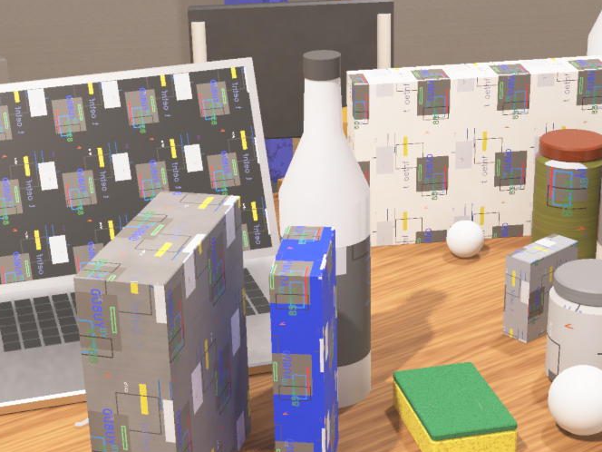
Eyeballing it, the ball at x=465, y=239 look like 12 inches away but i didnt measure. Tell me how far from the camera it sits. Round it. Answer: About 55 inches from the camera.
